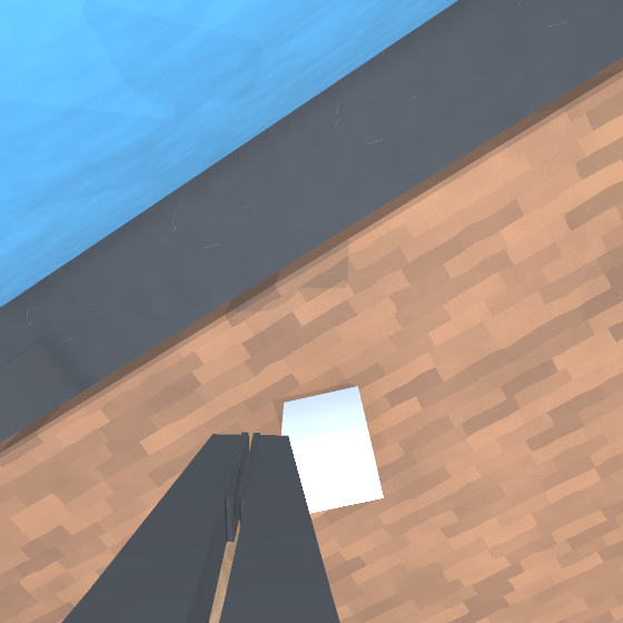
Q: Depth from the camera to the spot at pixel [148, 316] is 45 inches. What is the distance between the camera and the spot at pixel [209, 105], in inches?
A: 16.8 inches from the camera.
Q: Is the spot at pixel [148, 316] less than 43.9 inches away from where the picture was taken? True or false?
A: False.
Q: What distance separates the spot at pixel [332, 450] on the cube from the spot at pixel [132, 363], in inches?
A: I get 4.8 inches.
